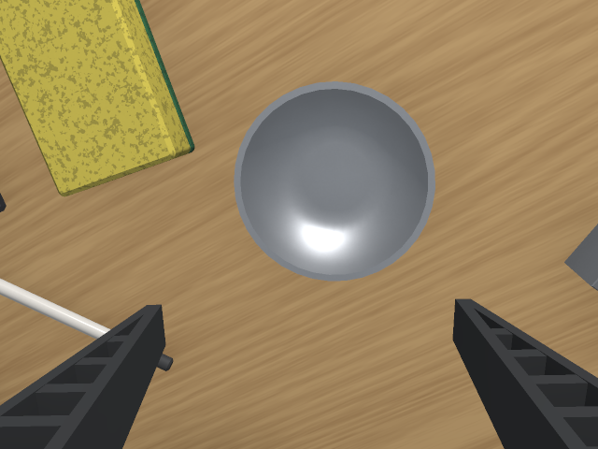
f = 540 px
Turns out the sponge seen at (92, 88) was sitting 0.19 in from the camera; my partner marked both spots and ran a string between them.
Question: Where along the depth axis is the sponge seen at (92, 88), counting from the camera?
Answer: About 9.3 in, going by the photo. Is 0.19 in a typo?

